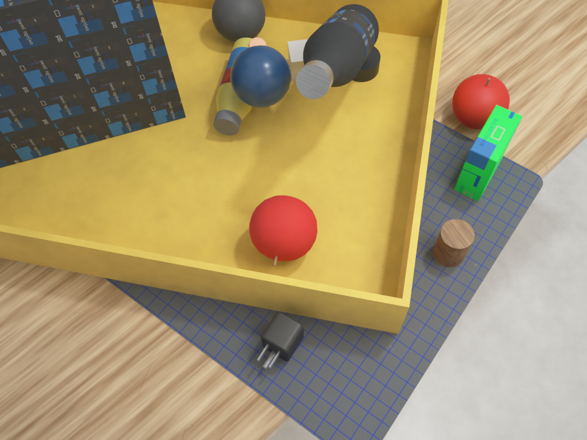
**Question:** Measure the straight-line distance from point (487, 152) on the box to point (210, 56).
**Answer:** Around 36.8 cm.

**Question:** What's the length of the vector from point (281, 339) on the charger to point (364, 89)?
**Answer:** Around 33.7 cm.

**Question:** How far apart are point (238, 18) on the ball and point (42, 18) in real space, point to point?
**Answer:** Around 24.8 cm.

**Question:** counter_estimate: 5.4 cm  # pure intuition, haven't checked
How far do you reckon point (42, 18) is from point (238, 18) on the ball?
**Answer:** Around 24.8 cm.

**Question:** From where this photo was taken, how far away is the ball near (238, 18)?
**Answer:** Around 73.5 cm.

